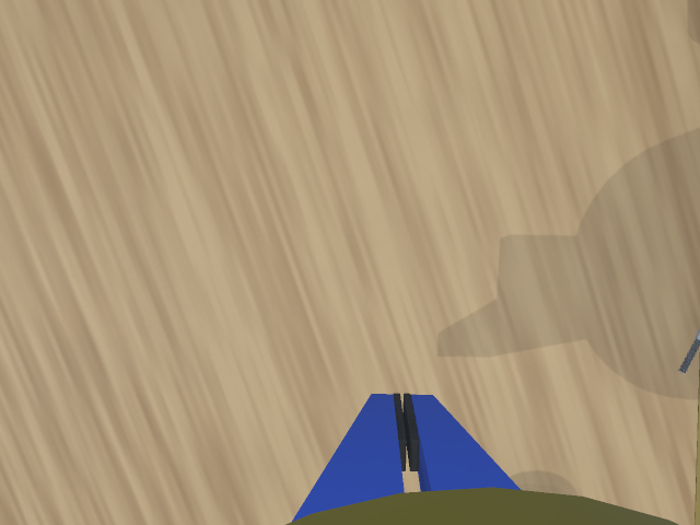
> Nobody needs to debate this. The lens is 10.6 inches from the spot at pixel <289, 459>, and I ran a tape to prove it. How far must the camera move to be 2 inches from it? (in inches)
8.6 inches
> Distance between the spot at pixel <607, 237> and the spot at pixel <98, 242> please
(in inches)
8.8 inches
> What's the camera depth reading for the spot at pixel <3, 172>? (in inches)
10.2 inches
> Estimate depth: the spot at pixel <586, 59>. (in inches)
9.7 inches
